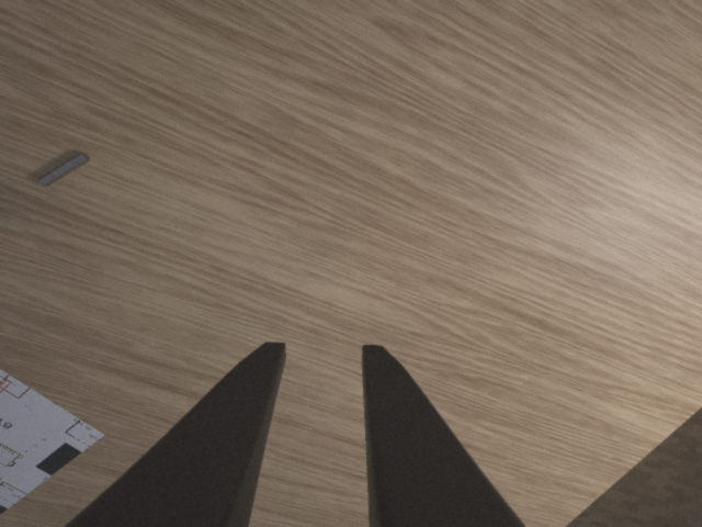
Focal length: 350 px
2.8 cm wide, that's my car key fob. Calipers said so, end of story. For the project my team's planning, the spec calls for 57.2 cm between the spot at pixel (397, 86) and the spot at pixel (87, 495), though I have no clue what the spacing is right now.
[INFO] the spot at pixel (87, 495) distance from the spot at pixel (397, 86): 44.6 cm.
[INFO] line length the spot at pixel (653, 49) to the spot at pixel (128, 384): 40.7 cm.
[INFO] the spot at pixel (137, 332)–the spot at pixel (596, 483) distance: 42.8 cm.
